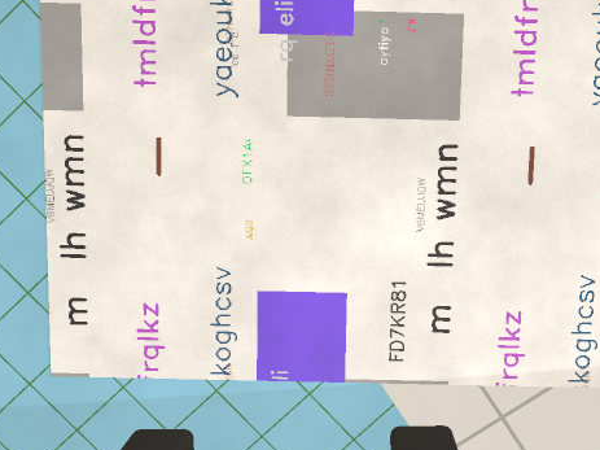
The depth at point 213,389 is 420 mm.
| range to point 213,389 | 420 mm |
